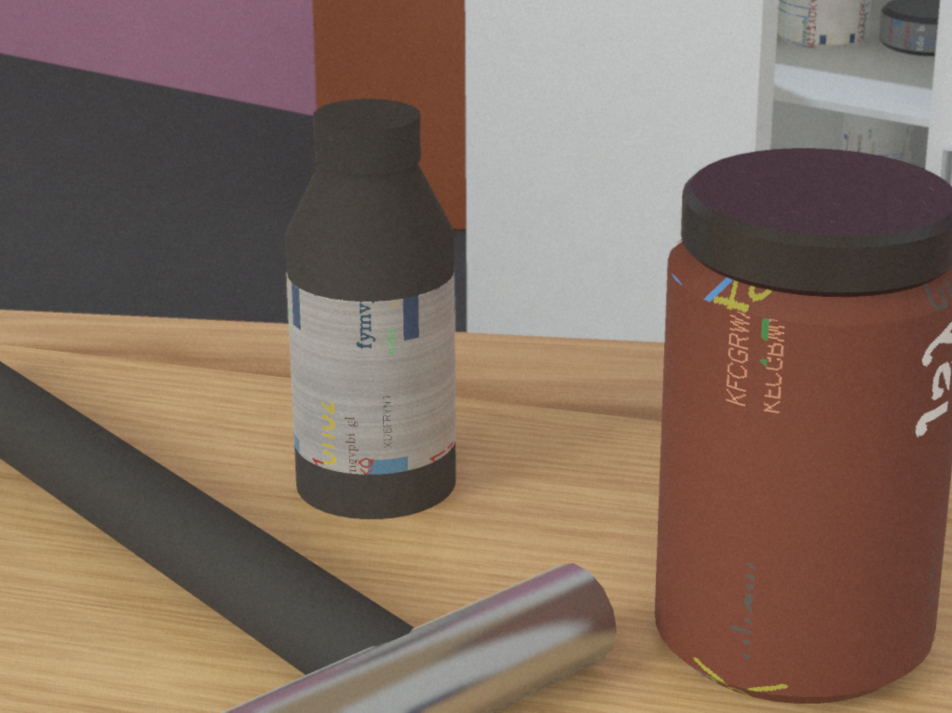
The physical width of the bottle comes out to 4.7 centimetres.
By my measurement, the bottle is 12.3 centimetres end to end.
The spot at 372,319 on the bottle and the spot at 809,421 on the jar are 15.2 centimetres apart.
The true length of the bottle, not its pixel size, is 12.3 centimetres.
